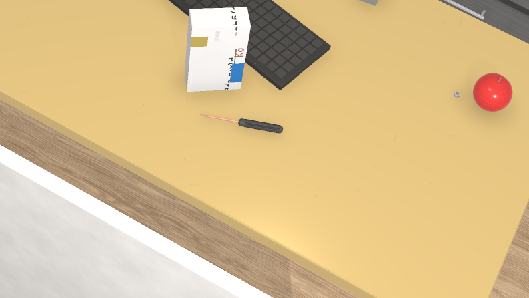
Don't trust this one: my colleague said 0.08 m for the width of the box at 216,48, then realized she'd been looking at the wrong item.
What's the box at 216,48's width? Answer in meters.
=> 0.09 m
